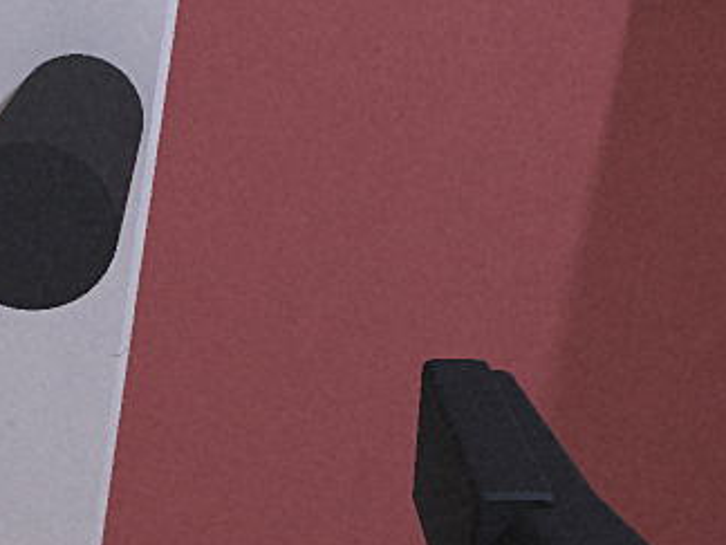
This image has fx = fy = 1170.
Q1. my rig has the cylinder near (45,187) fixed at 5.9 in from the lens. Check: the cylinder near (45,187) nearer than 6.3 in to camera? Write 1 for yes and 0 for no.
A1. 1

